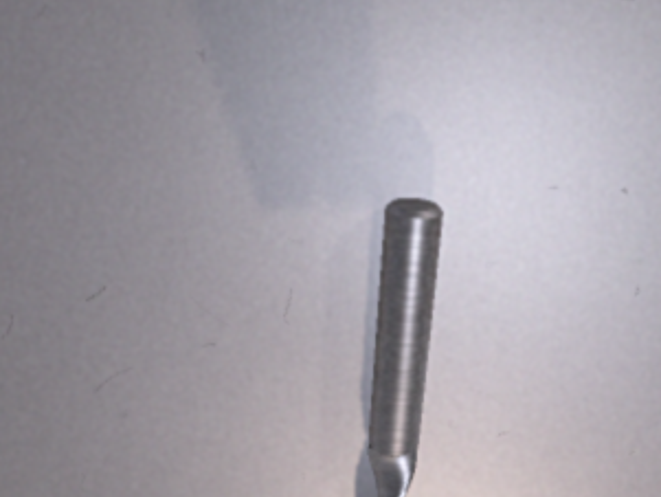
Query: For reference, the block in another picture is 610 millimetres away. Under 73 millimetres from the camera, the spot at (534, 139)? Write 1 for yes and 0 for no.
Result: 0
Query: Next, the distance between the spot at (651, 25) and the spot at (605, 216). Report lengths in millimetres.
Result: 29
